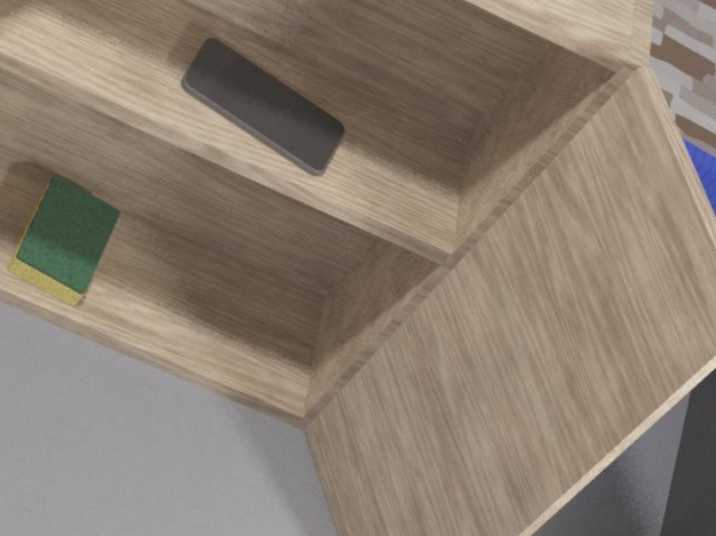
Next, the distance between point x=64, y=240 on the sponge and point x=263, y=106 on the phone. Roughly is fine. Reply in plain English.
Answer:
A straight line from point x=64, y=240 on the sponge to point x=263, y=106 on the phone would be 0.3 m long.
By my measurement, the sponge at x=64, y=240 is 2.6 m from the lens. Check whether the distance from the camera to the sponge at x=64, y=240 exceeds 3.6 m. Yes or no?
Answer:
no
